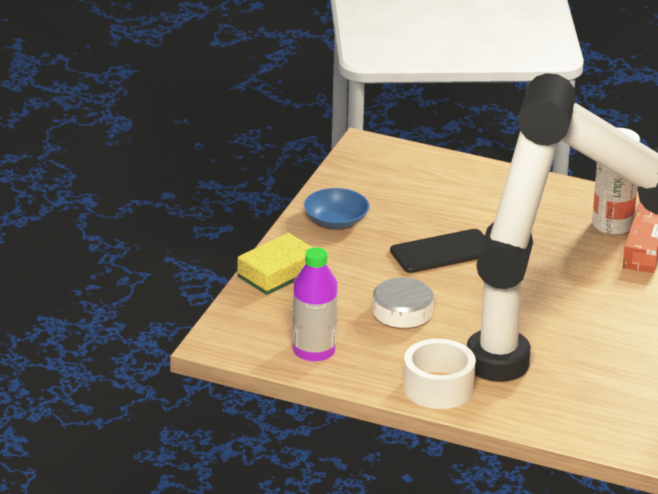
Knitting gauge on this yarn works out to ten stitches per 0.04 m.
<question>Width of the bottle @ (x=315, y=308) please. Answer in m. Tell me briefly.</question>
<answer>0.06 m</answer>
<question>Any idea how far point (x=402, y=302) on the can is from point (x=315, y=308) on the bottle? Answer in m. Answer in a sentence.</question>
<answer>My estimate is 0.16 m.</answer>
